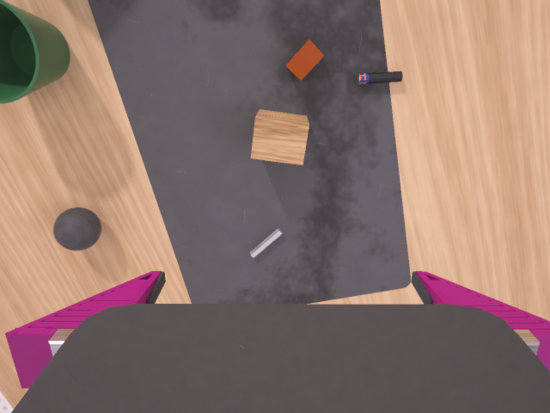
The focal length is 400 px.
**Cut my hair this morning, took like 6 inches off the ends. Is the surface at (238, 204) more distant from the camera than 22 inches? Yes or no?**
no

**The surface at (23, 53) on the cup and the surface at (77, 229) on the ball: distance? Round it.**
approximately 8 inches

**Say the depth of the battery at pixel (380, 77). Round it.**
approximately 16 inches

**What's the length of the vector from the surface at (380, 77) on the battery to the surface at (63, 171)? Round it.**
approximately 15 inches

